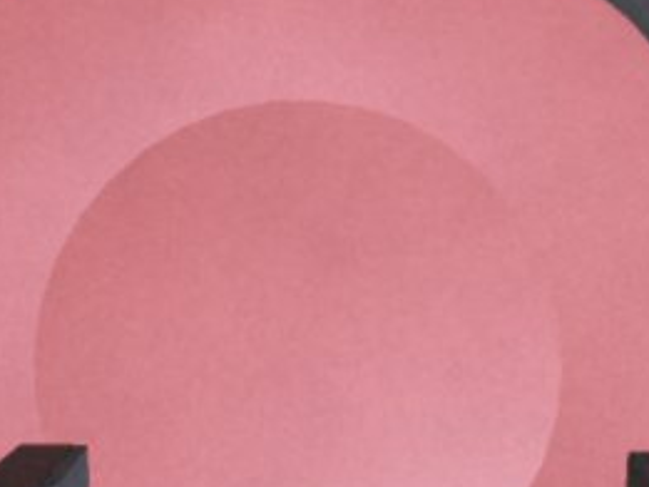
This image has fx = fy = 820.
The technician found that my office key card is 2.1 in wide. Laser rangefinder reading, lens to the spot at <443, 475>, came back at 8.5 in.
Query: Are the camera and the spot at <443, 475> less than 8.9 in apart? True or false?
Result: True.
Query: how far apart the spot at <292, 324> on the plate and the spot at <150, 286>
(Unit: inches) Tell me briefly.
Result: 1.5 in
